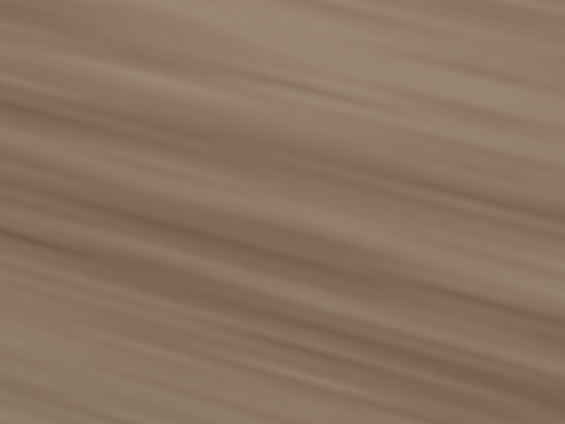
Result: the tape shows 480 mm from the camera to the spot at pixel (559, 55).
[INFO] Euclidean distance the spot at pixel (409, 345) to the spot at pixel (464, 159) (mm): 38
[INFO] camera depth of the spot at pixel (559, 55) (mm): 480
